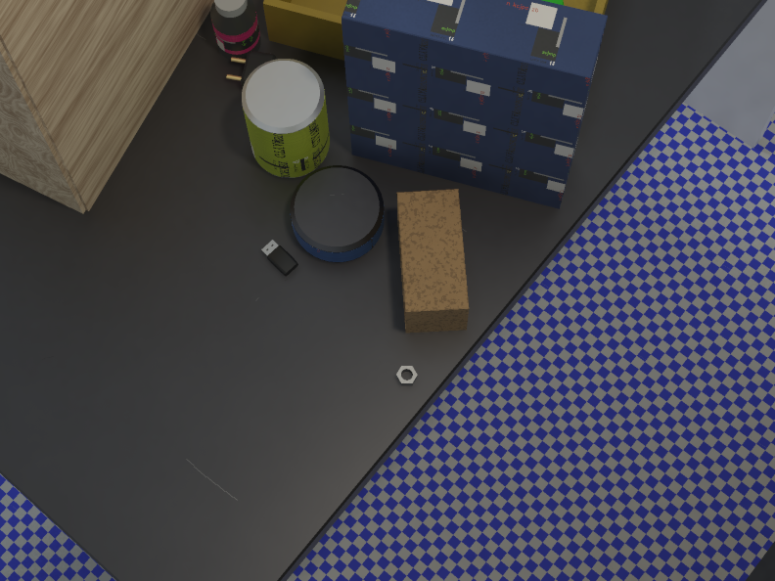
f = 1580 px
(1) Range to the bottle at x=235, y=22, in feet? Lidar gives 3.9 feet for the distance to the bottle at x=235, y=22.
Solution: That's 3.9 feet.
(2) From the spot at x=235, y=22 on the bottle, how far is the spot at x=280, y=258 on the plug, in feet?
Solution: Straight line: 0.6 feet.
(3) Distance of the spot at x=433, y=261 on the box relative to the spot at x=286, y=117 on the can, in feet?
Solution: I get 0.5 feet.
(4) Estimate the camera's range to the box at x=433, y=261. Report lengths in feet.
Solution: The depth is 3.6 feet.
